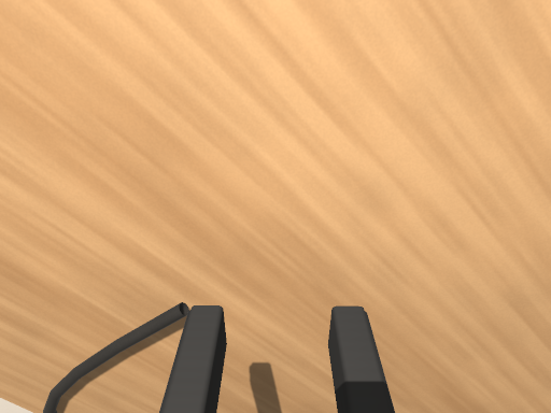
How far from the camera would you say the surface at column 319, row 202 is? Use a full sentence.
Along the camera's viewing axis, the surface at column 319, row 202 is 0.117m out.
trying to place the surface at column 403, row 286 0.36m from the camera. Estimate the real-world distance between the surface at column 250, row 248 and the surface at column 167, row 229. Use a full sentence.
A string stretched from the surface at column 250, row 248 to the surface at column 167, row 229 would measure 0.029m.
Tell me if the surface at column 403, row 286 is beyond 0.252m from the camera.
No
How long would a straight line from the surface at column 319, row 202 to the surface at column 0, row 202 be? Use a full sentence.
A straight line from the surface at column 319, row 202 to the surface at column 0, row 202 would be 0.106m long.
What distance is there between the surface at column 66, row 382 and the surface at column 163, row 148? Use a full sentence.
Between the surface at column 66, row 382 and the surface at column 163, row 148, the distance is 0.125m.
